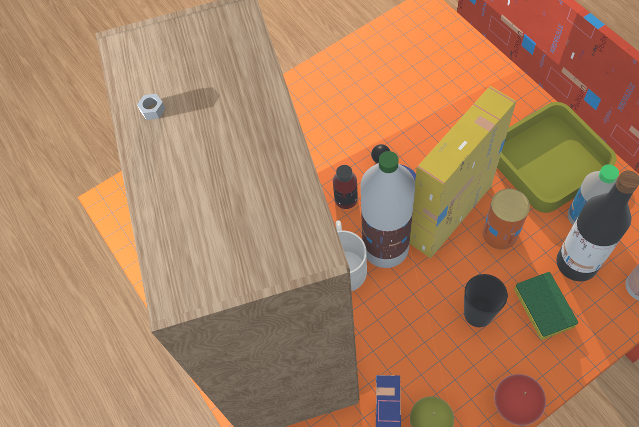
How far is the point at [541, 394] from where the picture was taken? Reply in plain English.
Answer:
The range from the camera to the point at [541, 394] is 113.4 cm.
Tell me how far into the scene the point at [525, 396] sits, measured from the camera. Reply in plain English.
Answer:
The range from the camera to the point at [525, 396] is 112.3 cm.
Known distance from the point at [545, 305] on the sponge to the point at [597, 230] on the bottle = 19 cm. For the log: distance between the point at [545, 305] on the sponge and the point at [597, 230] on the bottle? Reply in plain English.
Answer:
Between the point at [545, 305] on the sponge and the point at [597, 230] on the bottle, the distance is 19 cm.
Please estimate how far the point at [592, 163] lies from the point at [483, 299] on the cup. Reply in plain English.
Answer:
The distance from the point at [483, 299] on the cup to the point at [592, 163] is 38 cm.
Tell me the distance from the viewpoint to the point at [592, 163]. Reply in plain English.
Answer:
Measured from the camera, the point at [592, 163] is 141.6 cm away.
